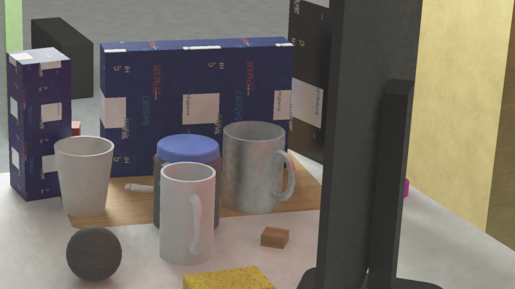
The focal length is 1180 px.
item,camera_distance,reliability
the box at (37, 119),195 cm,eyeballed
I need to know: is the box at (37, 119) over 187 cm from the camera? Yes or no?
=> No.
